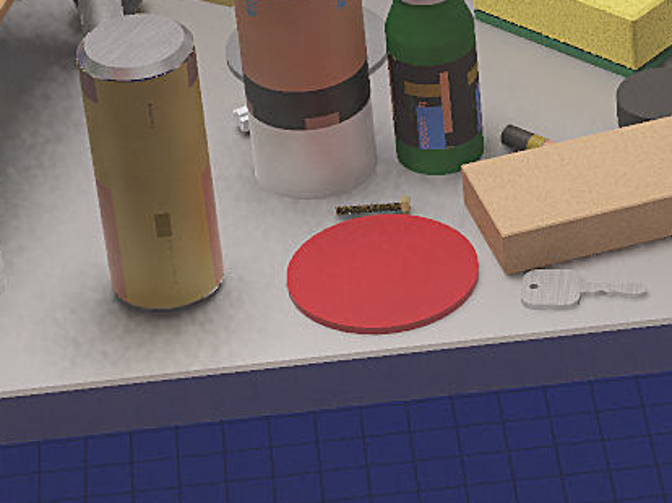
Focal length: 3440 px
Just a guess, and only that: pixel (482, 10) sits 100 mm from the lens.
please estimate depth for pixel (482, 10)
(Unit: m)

About 1.76 m

